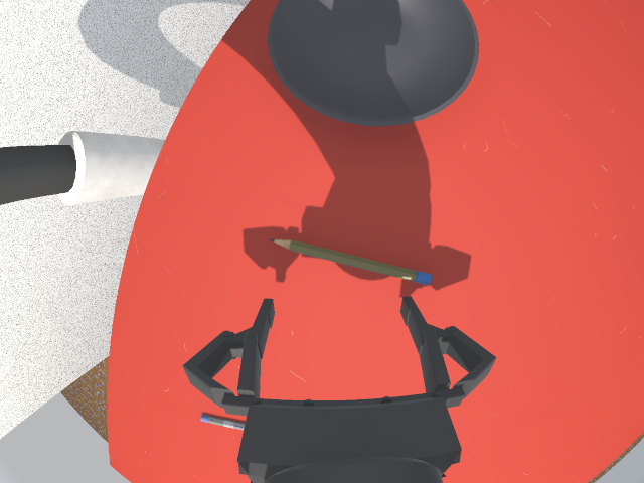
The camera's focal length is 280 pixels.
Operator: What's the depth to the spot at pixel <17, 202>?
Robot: Approx. 0.27 m
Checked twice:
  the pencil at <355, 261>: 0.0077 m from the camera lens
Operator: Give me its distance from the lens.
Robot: 0.0077 m can't be right. It looks like about 0.195 m.
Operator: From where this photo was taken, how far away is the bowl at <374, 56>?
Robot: Approx. 0.164 m
